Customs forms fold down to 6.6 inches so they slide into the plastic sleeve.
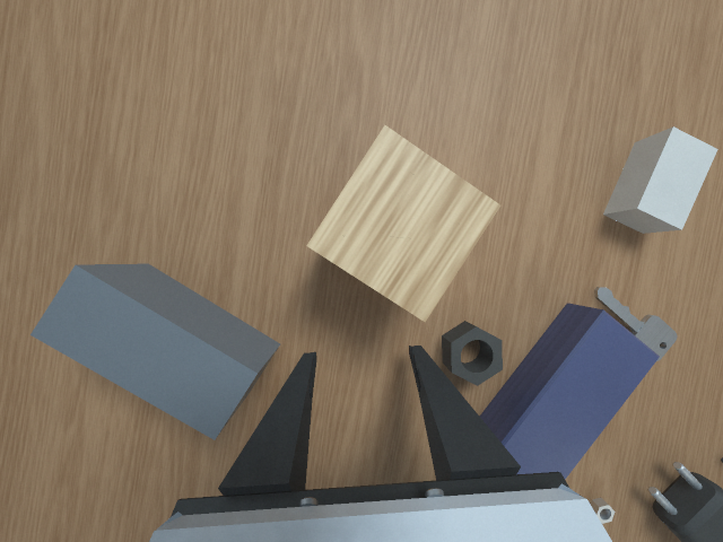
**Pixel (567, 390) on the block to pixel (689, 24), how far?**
Approximately 8.2 inches.

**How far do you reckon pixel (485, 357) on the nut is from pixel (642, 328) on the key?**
Approximately 3.6 inches.

